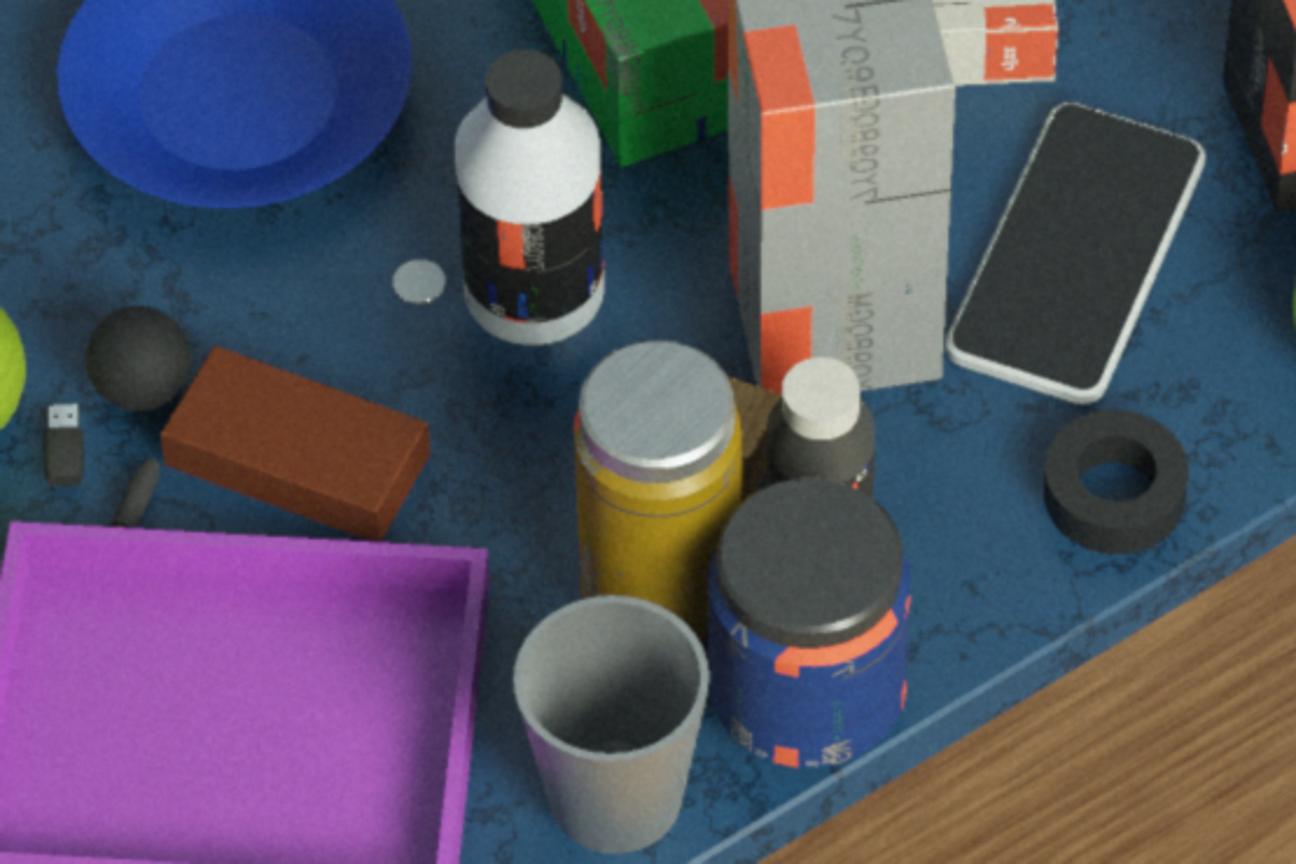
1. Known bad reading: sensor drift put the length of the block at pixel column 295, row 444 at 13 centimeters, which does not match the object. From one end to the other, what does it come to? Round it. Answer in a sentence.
Along its longest axis, the block at pixel column 295, row 444 measures 10 centimeters.
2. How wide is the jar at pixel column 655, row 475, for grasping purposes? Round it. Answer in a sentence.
Width-wise, the jar at pixel column 655, row 475 comes in at 6 centimeters.
